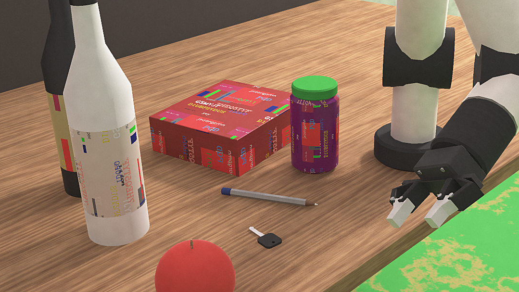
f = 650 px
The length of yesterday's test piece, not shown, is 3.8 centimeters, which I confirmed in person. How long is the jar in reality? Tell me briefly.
13.6 centimeters or so.
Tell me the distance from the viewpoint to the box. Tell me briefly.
Maybe 94.3 centimeters.
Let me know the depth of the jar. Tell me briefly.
It's roughly 88.2 centimeters from the lens.
